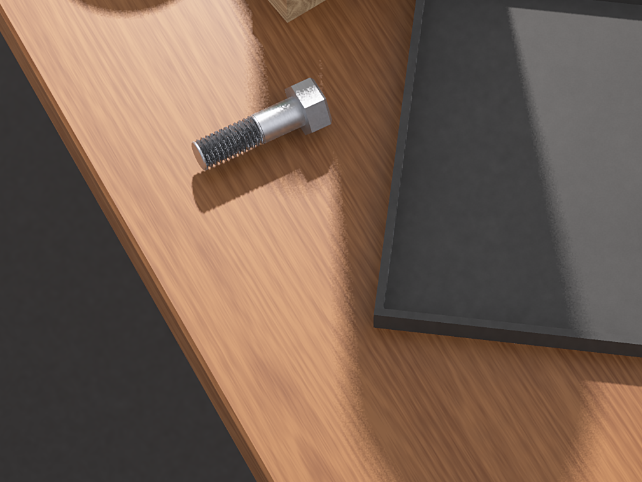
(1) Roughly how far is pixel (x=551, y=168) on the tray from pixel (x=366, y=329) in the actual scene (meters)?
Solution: 0.13
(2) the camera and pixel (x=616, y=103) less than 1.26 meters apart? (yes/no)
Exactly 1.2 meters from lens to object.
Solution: yes
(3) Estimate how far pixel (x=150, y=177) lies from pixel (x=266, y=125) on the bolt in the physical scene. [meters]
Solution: 0.06
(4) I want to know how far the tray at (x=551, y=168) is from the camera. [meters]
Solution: 1.18
